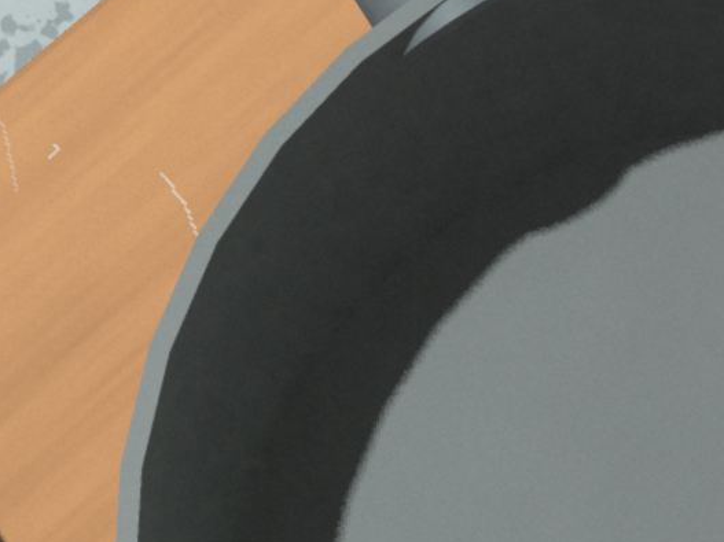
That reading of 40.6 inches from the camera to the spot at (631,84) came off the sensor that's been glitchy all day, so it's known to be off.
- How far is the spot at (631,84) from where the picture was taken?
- 19.1 inches
